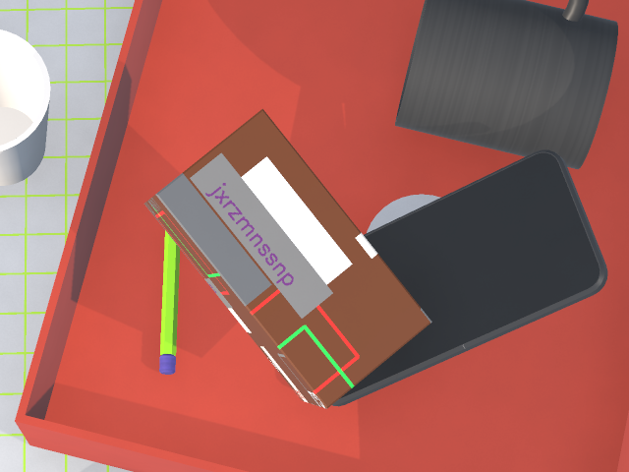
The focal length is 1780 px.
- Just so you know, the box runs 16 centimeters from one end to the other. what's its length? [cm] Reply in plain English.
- The true length of the box, not its pixel size, is 16 centimeters.
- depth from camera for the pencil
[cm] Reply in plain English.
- The distance from the camera to the pencil is 119.1 centimeters.
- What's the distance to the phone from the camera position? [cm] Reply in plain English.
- Measured from the camera, the phone is 112.8 centimeters away.
